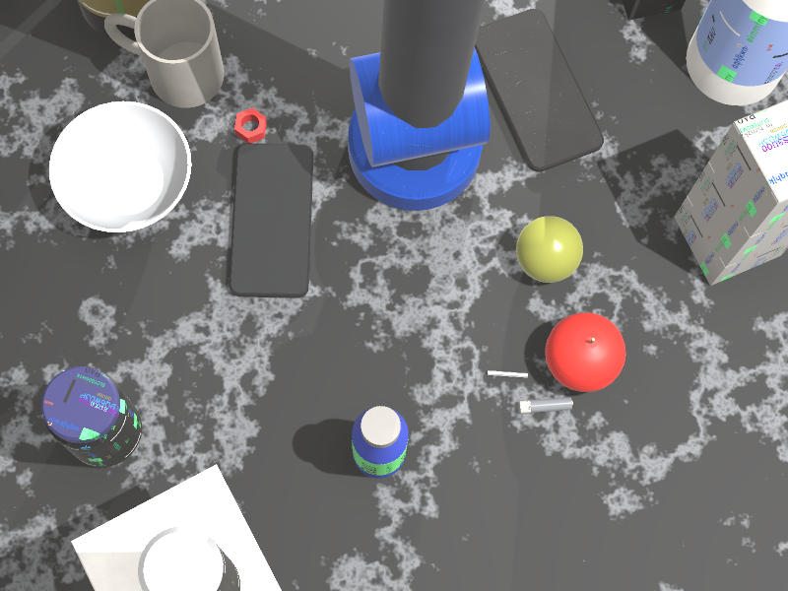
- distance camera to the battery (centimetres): 112.1
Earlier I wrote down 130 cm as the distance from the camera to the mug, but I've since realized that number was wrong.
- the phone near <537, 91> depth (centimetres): 120.9
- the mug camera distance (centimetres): 121.4
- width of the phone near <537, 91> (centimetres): 7.2
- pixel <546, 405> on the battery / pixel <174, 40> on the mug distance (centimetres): 46.8
